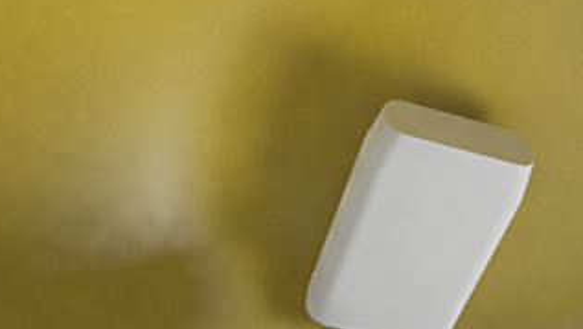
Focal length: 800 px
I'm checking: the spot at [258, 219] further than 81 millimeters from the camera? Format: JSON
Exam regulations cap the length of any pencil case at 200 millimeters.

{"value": true}

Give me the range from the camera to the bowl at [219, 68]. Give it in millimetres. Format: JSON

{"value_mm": 101}

